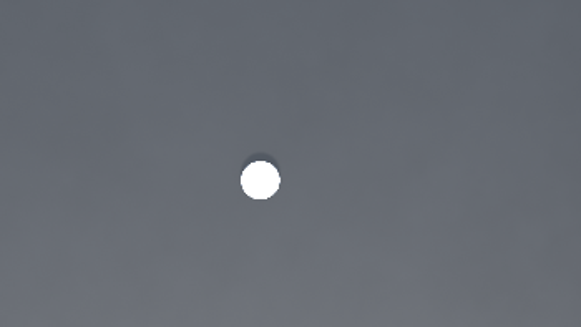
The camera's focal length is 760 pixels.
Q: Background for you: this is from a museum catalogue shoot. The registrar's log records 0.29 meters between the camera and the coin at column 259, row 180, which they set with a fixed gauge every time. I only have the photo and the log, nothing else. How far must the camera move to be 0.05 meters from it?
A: 0.24 meters.
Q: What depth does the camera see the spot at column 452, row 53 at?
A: 0.29 meters.
